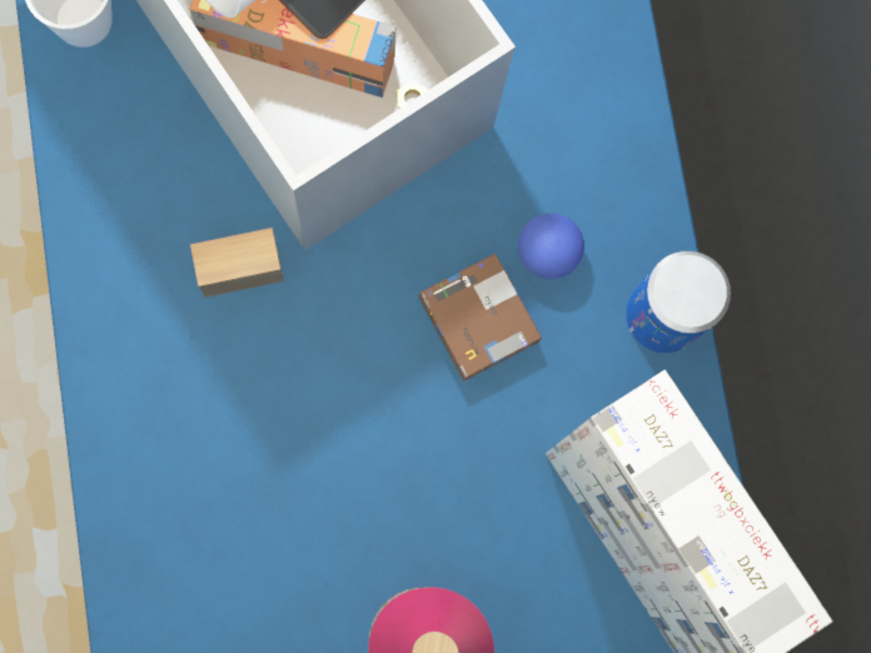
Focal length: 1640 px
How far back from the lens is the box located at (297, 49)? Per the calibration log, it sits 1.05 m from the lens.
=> Measured from the camera, the box located at (297, 49) is 1.05 m away.
